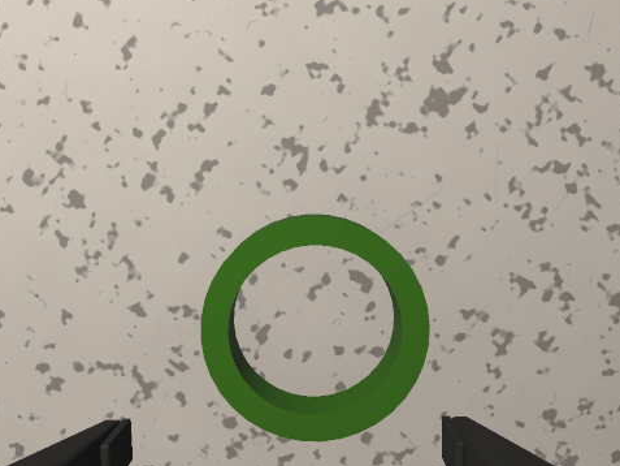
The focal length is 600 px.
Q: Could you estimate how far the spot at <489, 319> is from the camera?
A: About 29 cm.
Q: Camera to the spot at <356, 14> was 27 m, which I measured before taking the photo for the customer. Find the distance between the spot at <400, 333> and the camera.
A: About 26 cm.
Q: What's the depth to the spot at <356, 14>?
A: About 27 cm, going by the photo. Is 27 m a typo?
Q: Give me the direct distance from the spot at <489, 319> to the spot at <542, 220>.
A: About 5 cm.
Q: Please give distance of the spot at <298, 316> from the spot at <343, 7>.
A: About 14 cm.
